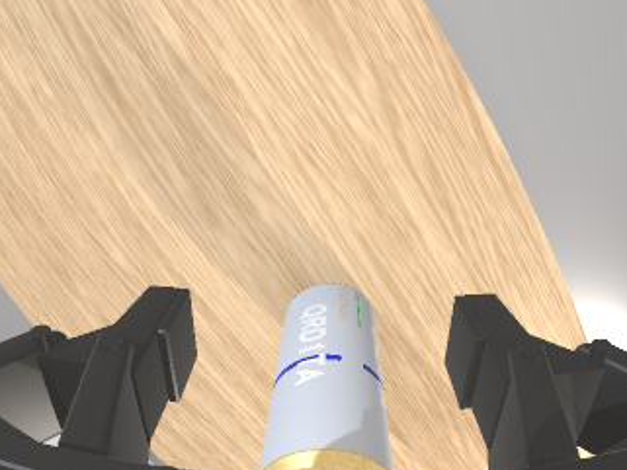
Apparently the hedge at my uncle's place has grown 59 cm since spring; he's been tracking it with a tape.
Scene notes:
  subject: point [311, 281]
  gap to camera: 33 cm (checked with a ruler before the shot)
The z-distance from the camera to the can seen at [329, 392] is 22 cm.
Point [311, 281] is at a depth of 33 cm.
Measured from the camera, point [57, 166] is 31 cm away.
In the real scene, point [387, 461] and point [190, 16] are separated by 26 cm, point to point.
